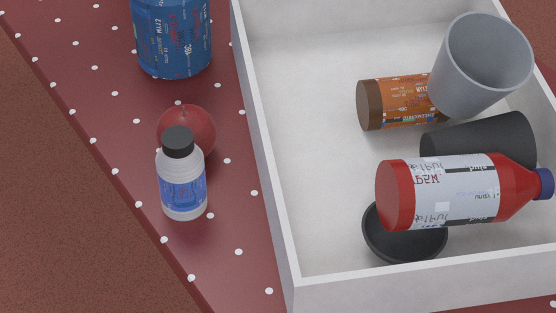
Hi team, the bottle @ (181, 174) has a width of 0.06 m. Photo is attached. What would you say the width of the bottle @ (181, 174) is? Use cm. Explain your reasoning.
Actual size = 6.0 cm (given)
So the width is 6.0 cm.
